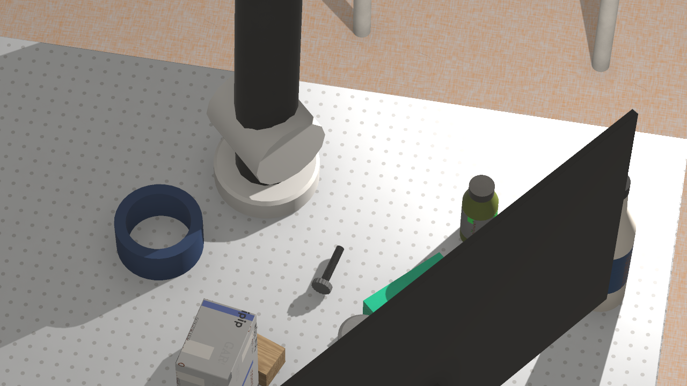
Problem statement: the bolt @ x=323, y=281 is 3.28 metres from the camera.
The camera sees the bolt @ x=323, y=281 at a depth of 3.28 metres.
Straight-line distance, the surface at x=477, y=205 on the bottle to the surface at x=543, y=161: 0.17 metres.
